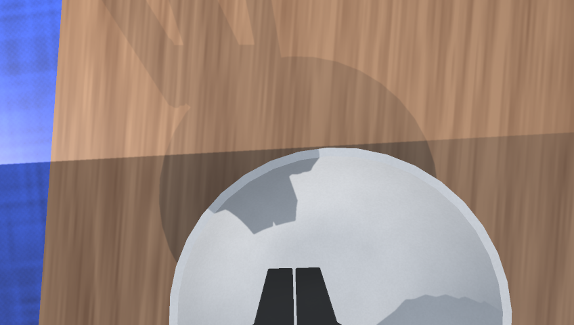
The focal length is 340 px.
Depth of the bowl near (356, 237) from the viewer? ~14.3 cm.
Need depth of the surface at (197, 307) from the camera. ~12.9 cm.
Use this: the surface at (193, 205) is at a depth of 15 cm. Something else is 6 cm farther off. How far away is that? 21 cm.
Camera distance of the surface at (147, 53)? ~15.1 cm.
